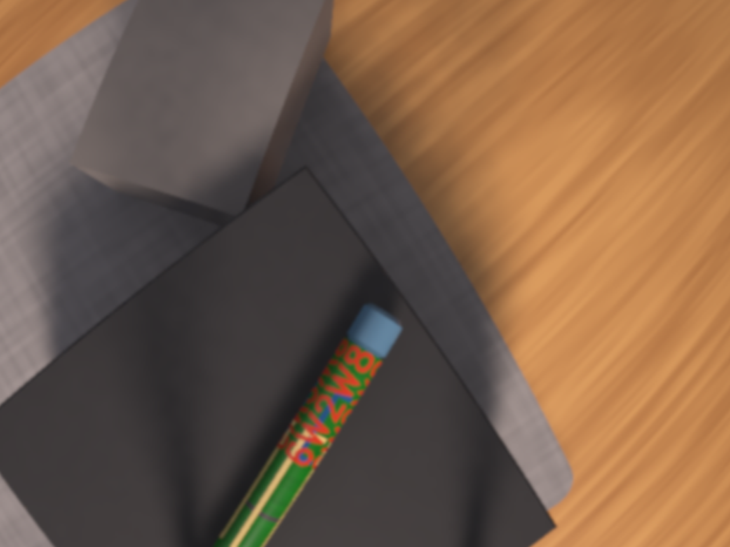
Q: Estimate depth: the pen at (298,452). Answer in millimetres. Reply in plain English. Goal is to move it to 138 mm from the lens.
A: The z-distance from the camera to the pen at (298,452) is 124 millimeters.
